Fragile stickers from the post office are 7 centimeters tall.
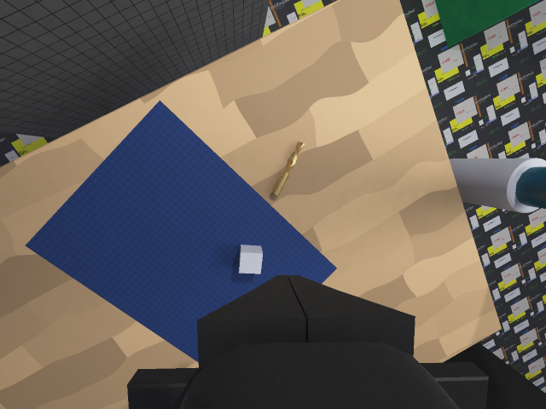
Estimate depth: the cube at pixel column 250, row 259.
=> 33 centimeters
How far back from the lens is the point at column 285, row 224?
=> 36 centimeters
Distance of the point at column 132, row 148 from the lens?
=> 31 centimeters
